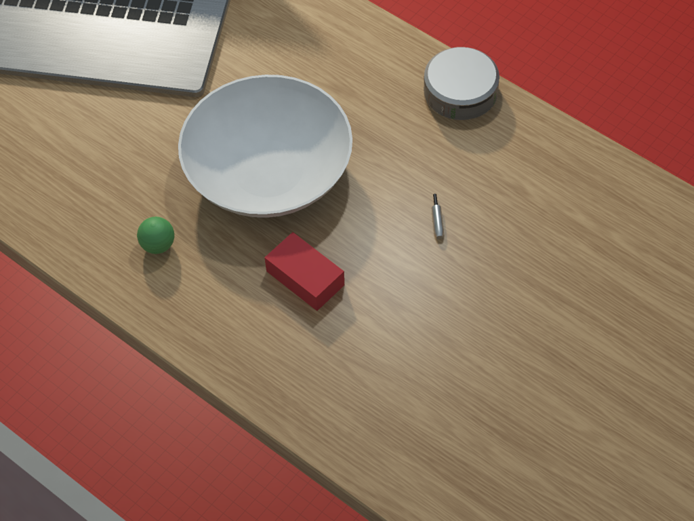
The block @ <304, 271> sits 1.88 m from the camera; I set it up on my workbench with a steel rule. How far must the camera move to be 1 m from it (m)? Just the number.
0.88

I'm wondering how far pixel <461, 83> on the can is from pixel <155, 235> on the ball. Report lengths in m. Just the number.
0.48

